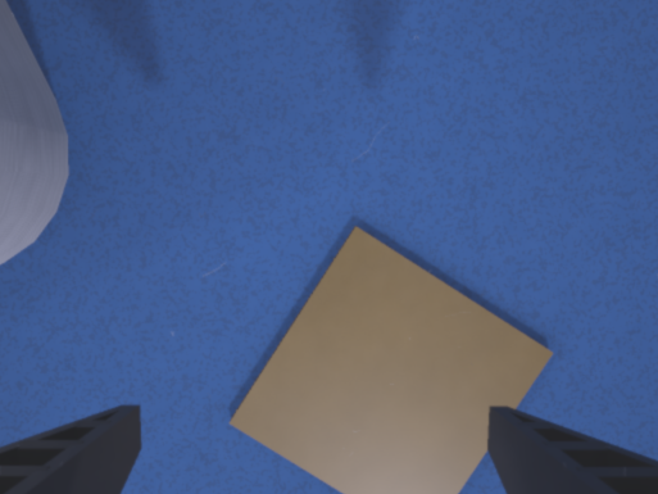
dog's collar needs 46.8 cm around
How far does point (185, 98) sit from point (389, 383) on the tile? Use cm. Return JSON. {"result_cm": 14.9}
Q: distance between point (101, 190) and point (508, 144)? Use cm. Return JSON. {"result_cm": 17.5}
